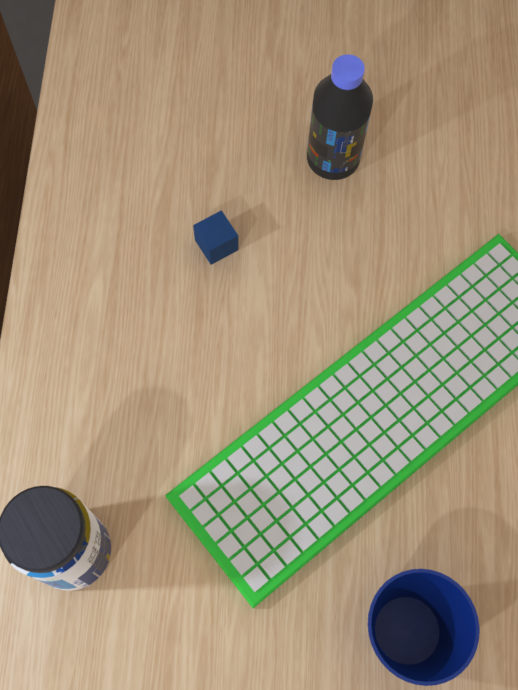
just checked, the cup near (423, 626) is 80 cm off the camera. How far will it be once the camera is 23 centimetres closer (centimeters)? Going by the figure you gave, it's 57 centimetres.
